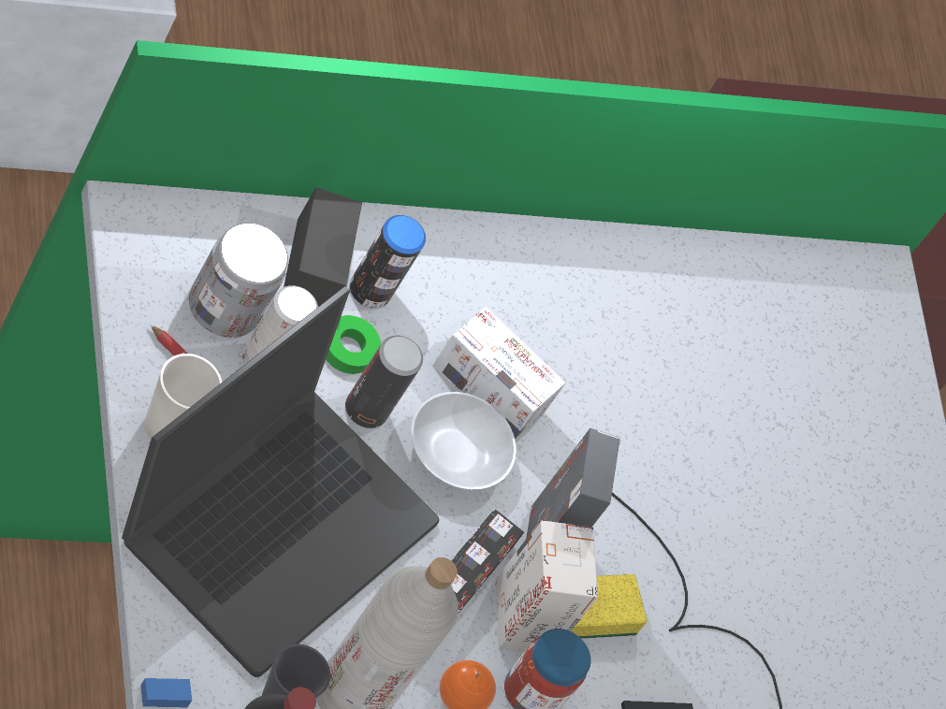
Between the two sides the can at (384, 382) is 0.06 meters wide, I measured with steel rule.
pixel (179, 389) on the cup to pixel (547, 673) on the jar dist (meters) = 0.62
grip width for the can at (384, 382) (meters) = 0.06
